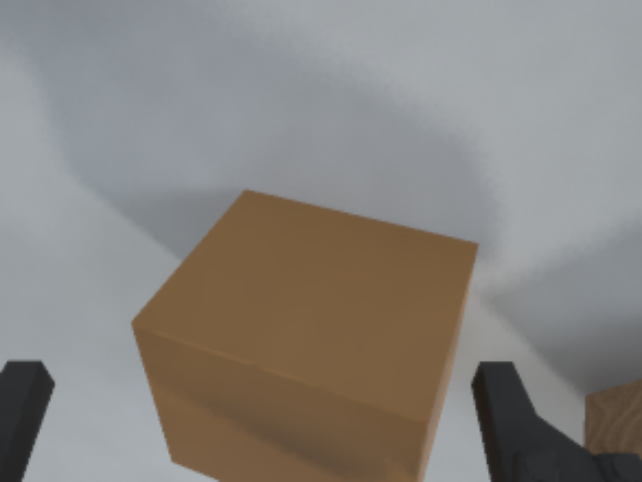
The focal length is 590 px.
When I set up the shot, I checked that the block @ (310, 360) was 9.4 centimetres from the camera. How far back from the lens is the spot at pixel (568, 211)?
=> The depth is 10.5 centimetres.
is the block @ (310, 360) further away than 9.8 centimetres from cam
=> No.
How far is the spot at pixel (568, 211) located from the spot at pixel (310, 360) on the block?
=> It comes to 5.3 centimetres.
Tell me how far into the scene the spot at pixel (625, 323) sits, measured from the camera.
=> 11.5 centimetres.
